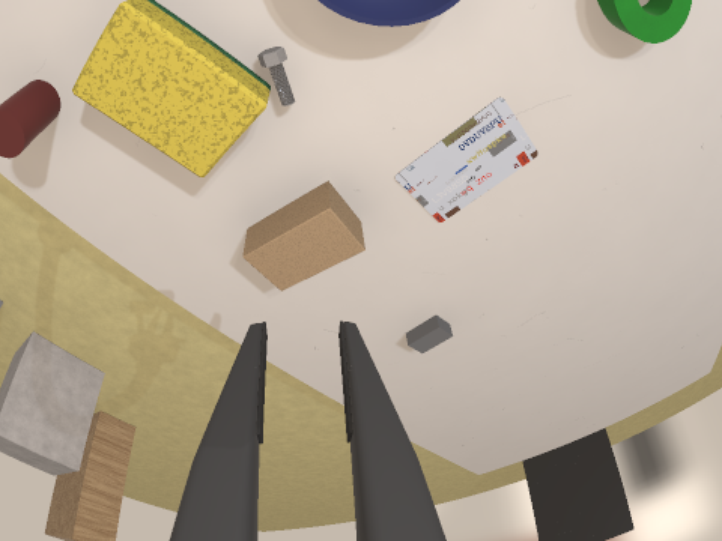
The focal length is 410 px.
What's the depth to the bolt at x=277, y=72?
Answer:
~19.1 centimeters
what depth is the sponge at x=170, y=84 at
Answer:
~16.8 centimeters
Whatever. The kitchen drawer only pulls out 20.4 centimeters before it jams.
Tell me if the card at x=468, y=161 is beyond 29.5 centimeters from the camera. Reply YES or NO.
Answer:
NO
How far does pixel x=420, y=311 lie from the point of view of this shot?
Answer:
~35.9 centimeters
